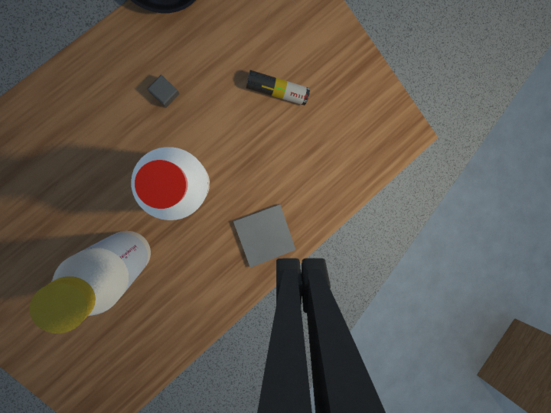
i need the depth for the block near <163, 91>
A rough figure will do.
Approximately 30 cm.
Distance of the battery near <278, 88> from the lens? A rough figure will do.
32 cm.
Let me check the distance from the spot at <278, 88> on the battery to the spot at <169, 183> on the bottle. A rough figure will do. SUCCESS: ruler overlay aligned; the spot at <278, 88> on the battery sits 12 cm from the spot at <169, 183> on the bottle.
12 cm
